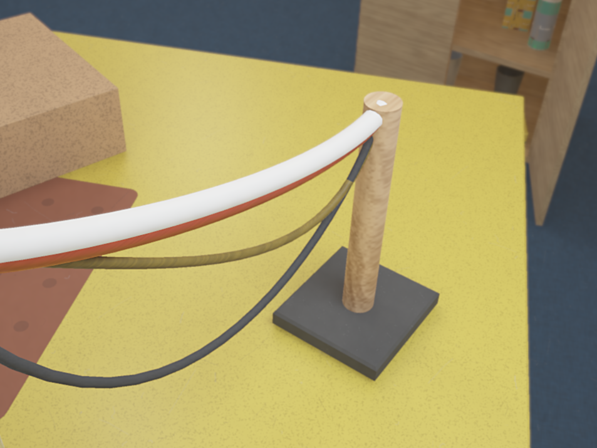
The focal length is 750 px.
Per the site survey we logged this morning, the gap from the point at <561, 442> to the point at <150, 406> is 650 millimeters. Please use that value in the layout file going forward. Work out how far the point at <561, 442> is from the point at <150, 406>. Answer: 650 millimeters.
